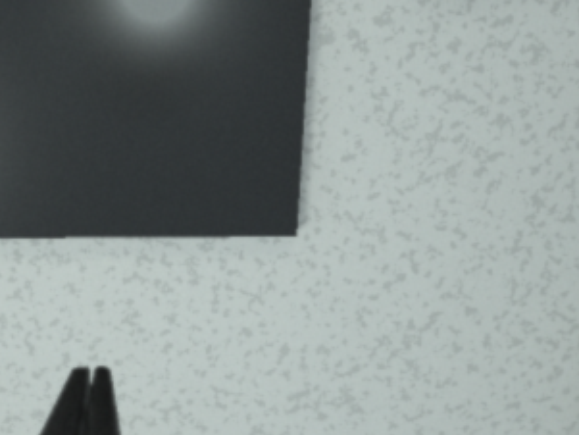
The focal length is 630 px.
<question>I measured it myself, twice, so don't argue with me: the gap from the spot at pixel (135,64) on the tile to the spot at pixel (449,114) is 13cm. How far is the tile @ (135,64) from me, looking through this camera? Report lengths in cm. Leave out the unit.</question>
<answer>23.4</answer>
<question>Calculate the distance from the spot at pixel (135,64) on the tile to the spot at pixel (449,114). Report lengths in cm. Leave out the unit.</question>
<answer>13</answer>
